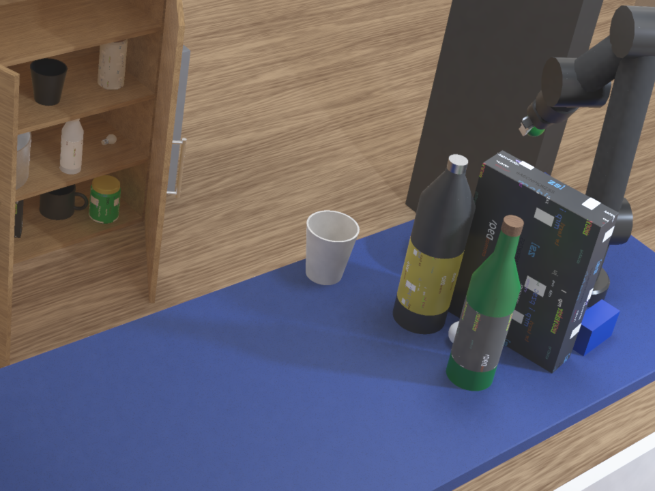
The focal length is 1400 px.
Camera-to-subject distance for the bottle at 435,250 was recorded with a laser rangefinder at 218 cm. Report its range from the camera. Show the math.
Depth = 218.0 cm (given)
There's nothing to calculate: the depth is 218.0 cm.
